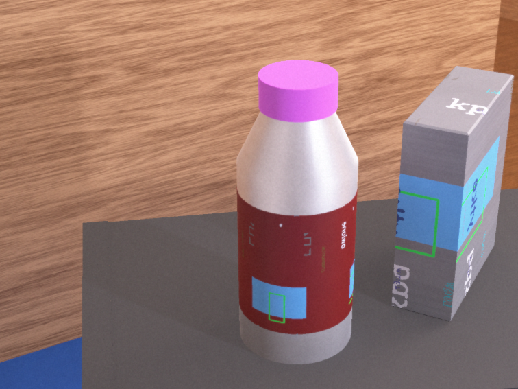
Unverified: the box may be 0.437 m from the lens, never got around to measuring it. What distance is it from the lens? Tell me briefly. In camera coordinates, the box has a depth of 0.403 m.
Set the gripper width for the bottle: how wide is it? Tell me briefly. The span of the bottle from edge to edge is 0.046 m.
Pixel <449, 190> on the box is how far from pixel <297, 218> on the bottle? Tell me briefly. Straight-line distance, pixel <297, 218> on the bottle to pixel <449, 190> on the box: 0.07 m.
